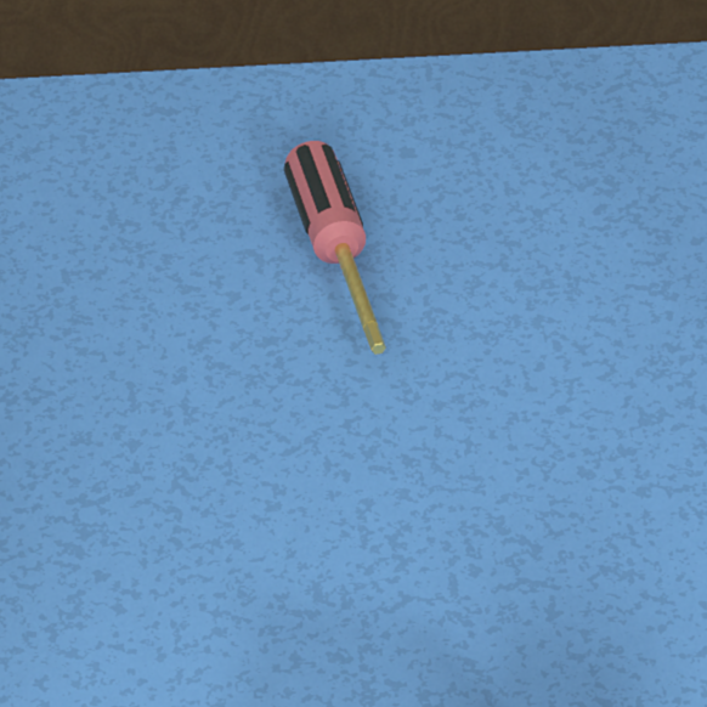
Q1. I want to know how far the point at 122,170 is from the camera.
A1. 1.112 m from the camera.

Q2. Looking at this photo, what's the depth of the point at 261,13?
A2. Roughly 1.441 m from the viewpoint.

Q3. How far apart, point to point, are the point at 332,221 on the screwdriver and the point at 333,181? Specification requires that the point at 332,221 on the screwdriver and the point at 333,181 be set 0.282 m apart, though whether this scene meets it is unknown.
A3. It's about 0.019 m.

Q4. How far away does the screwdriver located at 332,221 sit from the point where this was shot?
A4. Around 1.067 m.

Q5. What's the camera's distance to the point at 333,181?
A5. I'd say 1.082 m.

